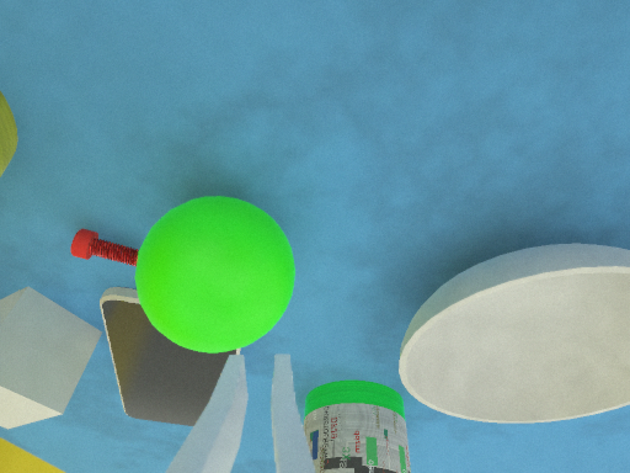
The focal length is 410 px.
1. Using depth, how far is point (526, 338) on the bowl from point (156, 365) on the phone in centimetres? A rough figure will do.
21 cm
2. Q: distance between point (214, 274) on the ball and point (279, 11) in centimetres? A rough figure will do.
8 cm
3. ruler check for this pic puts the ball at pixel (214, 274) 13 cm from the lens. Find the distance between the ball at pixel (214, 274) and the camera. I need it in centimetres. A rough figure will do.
13 cm
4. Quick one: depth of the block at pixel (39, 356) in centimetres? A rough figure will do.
21 cm
